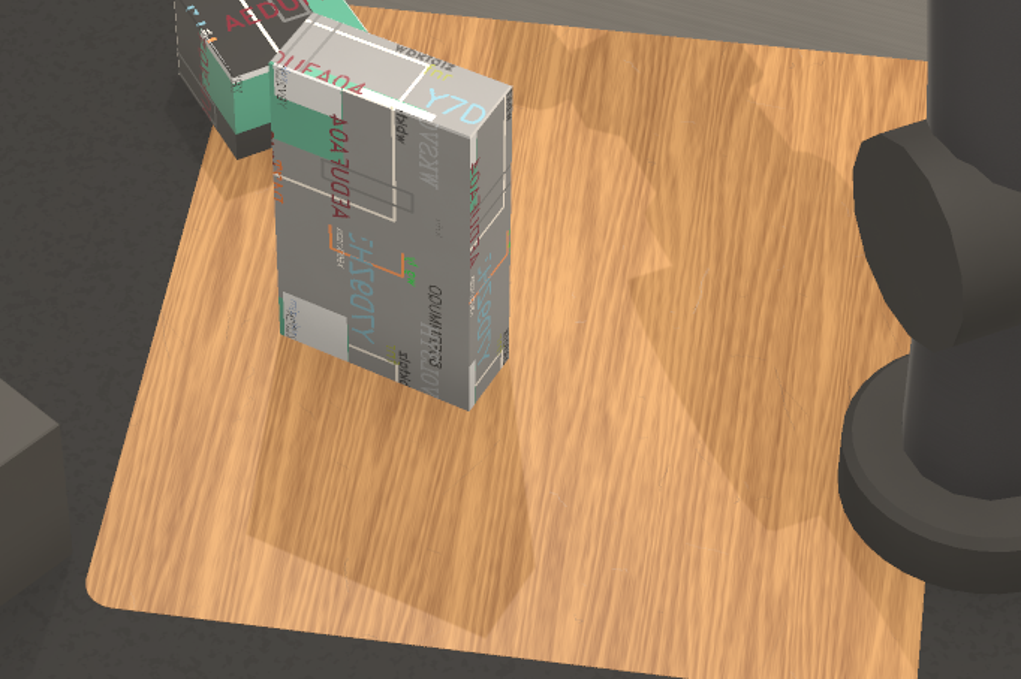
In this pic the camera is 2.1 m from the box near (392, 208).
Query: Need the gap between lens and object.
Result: 2.1 m
